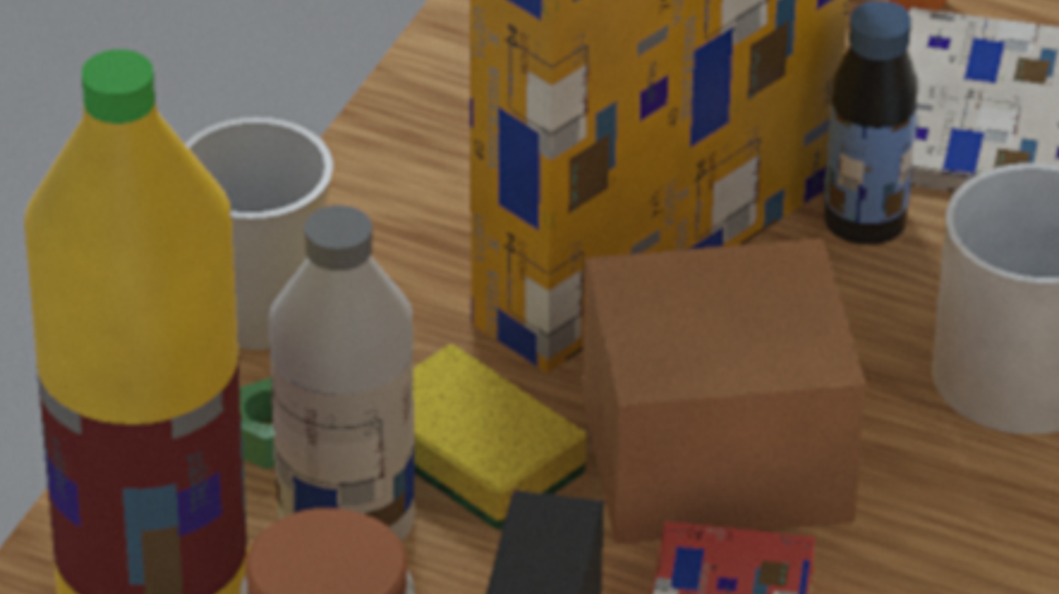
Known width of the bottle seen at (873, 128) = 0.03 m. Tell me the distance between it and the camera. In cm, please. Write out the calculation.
Real span = 3.0 cm (your figure)
Opposite edges: (829, 119), (913, 126)
Apparent span = √((913 - 829)² + (126 - 119)²) = 84 px
Focal length ≈ 4490 px
Distance = focal length · real span / apparent span = 4490 · 3.0 / 84 = 160.4 cm
